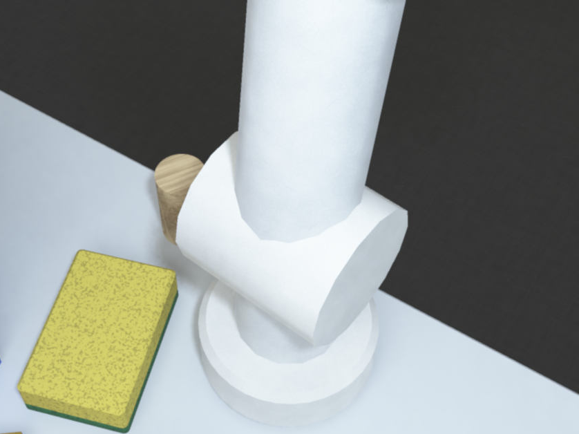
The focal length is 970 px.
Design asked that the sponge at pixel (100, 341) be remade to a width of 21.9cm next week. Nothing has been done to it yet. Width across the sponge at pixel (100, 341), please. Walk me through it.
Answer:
Depth ≈ 50.4 cm
Edge pixels: (46, 320), (155, 359)
Apparent size = √((155 - 46)² + (359 - 320)²) = 116 px
Actual size = depth · apparent size / focal length = 50.4 · 116 / 970 = 6.0 cm
